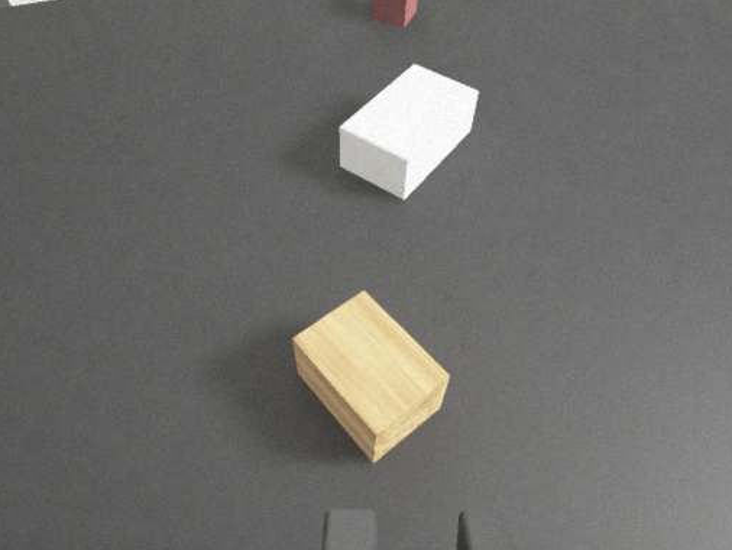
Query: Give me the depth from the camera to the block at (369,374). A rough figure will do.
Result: 0.19 m.
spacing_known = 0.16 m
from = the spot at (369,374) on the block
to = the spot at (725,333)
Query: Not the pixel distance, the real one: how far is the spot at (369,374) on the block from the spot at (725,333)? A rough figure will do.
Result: 0.16 m.
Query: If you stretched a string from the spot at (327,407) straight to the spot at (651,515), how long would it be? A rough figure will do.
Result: 0.12 m.
